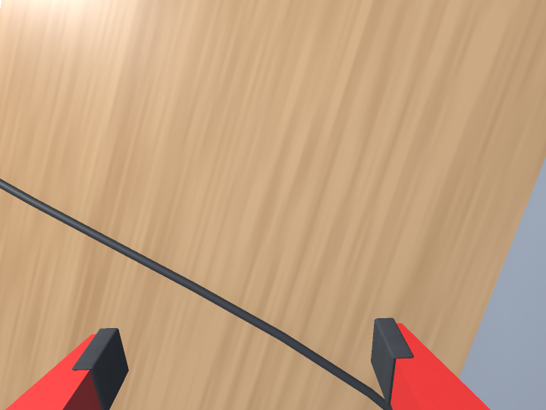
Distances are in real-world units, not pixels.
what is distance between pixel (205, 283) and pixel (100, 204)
5.1 cm
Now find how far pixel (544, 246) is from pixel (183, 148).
12.9 cm
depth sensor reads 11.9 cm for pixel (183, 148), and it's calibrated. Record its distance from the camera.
11.9 cm
